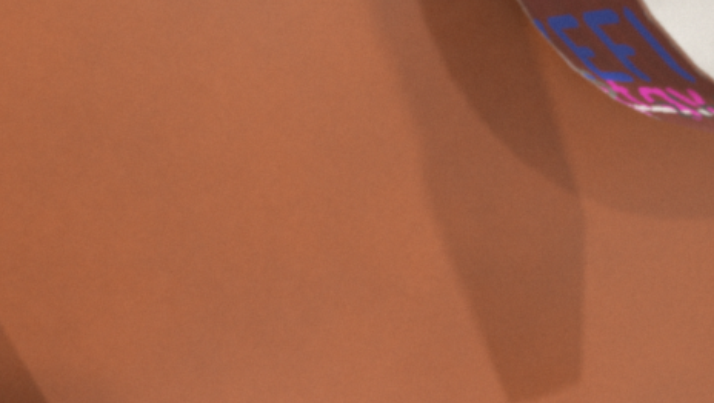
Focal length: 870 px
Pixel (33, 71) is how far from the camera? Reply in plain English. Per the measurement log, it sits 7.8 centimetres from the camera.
The distance from the camera to pixel (33, 71) is 7.8 centimetres.
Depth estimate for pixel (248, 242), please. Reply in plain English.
Pixel (248, 242) is at a depth of 8.5 centimetres.
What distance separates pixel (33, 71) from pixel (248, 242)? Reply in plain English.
The distance from pixel (33, 71) to pixel (248, 242) is 2.6 centimetres.
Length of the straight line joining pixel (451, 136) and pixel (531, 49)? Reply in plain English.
A straight line from pixel (451, 136) to pixel (531, 49) would be 1.2 centimetres long.
